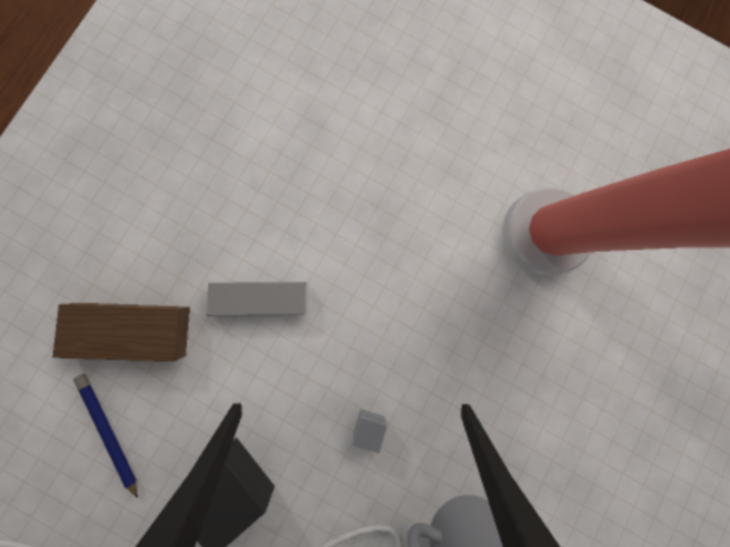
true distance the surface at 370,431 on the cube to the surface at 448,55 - 40 cm
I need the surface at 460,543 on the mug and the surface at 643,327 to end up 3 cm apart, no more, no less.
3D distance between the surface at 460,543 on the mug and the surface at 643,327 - 28 cm
